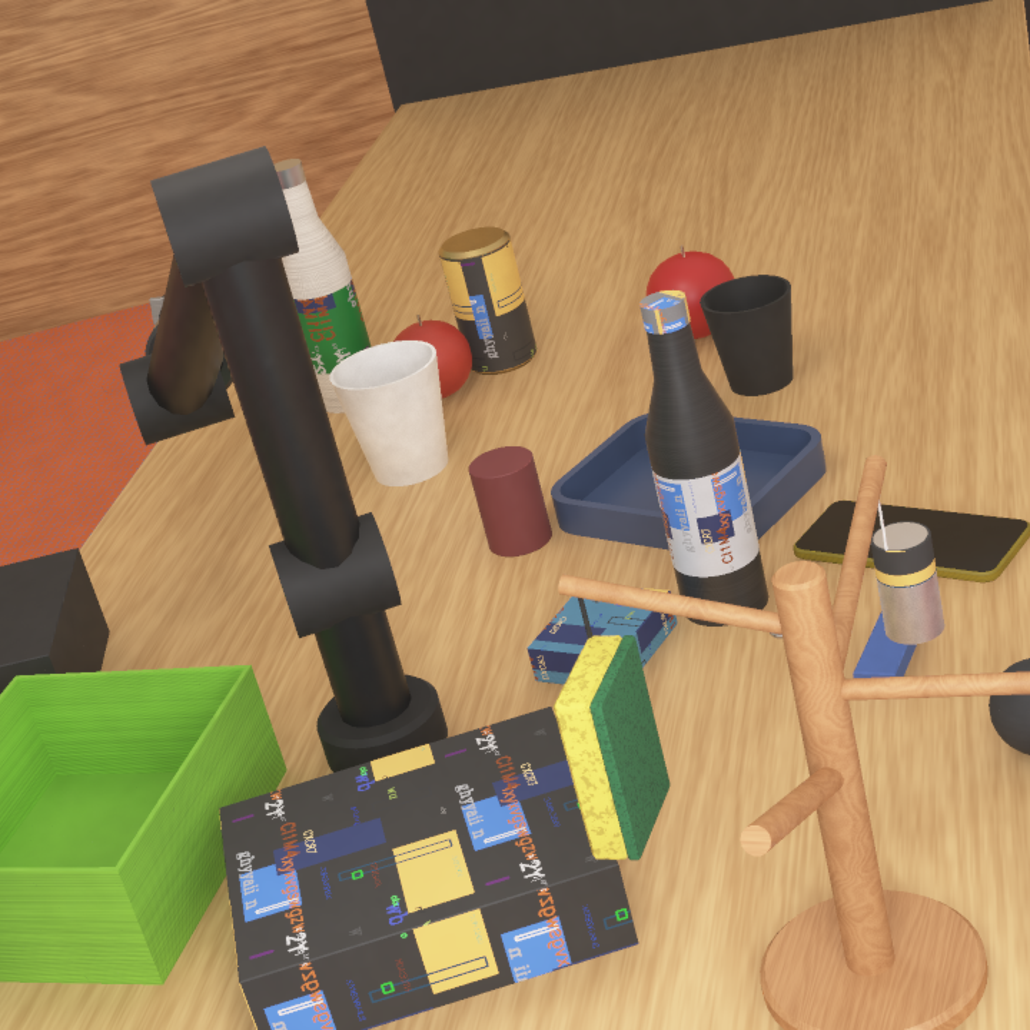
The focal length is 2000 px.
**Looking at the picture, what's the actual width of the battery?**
31 mm

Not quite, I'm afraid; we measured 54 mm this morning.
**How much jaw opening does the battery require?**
54 mm

